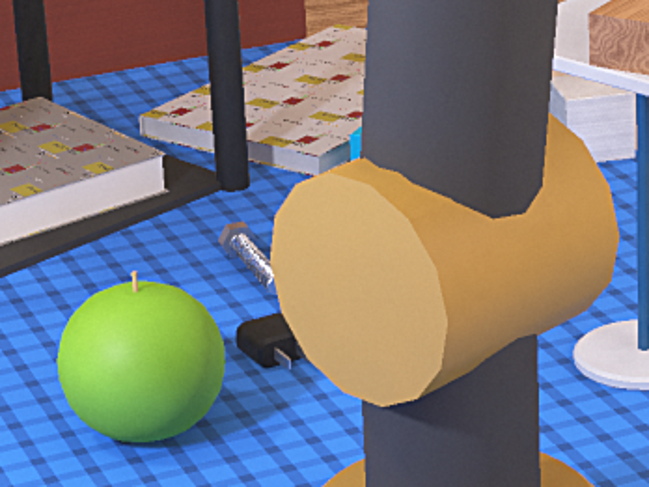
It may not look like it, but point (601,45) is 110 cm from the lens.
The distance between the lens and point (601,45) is 110 cm.
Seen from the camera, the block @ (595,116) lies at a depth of 143.1 cm.
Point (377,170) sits 93.9 cm from the camera.
